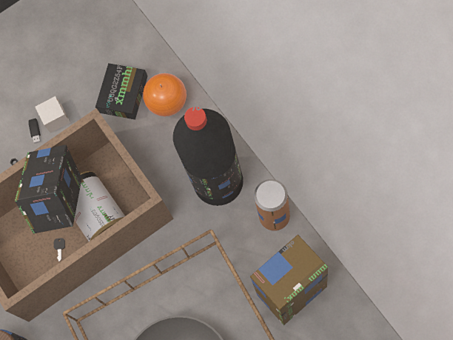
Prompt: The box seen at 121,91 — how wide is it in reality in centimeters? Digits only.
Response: 8

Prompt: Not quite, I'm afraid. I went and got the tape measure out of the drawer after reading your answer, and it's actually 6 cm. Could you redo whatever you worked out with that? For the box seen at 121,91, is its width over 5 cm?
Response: Yes

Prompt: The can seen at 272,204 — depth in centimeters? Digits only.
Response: 107

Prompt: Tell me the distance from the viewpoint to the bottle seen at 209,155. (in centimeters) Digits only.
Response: 101

